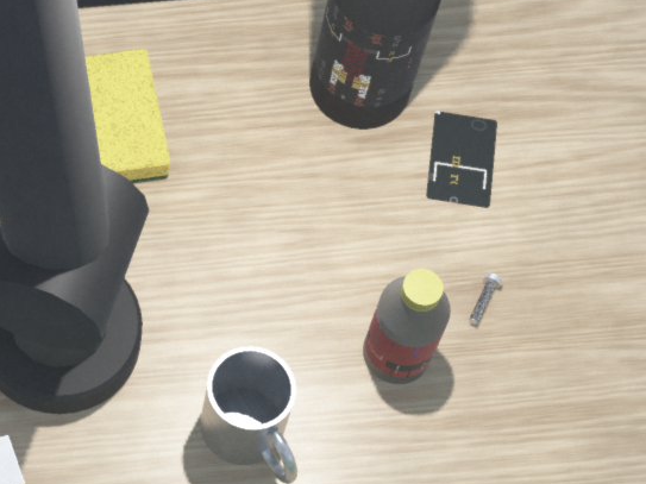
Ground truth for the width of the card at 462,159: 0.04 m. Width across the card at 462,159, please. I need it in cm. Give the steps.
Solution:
Real span = 4.0 cm, as given
There's nothing to calculate: the width is 4.0 cm.
